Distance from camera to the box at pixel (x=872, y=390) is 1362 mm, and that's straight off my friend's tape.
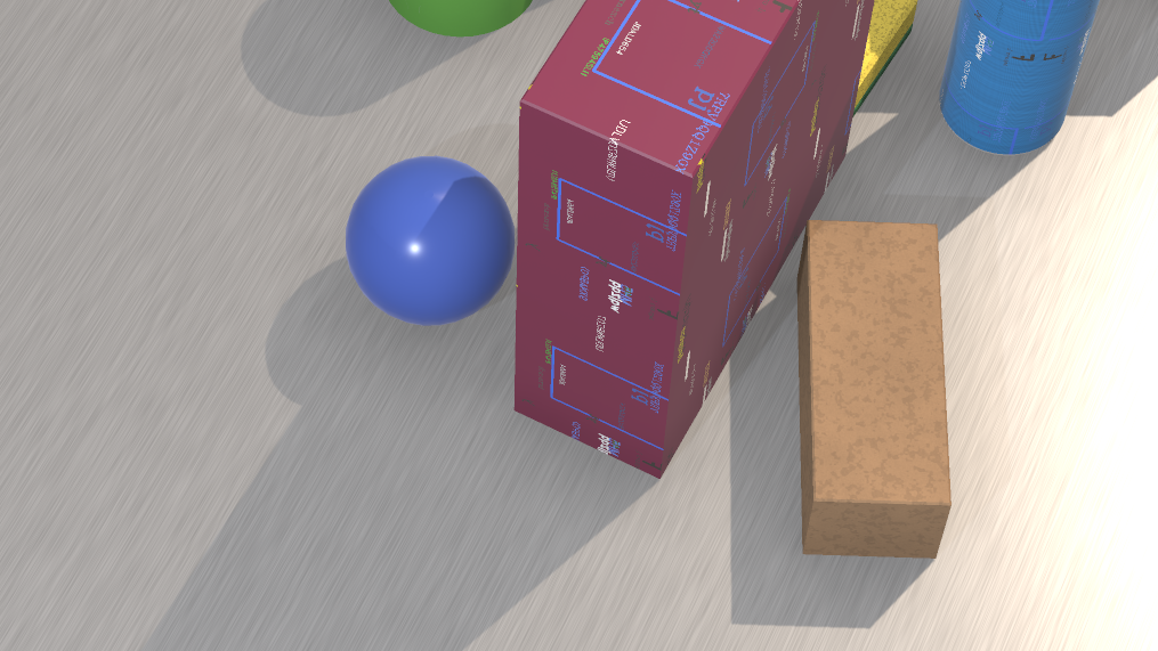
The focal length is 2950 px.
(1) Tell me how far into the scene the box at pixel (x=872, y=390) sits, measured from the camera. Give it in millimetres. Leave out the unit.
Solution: 1362
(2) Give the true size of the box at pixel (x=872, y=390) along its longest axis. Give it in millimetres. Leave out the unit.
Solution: 160
